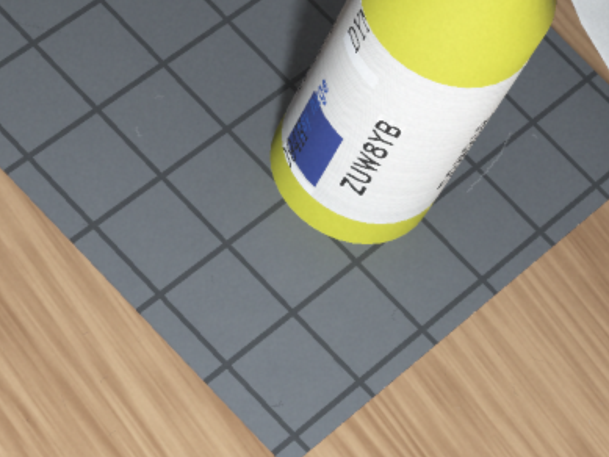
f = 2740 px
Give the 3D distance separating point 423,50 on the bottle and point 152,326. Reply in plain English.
It's about 14 cm.
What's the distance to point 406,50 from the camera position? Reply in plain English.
Maybe 88.2 cm.
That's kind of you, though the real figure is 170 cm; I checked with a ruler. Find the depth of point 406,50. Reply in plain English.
No need to estimate: it's 170 cm.
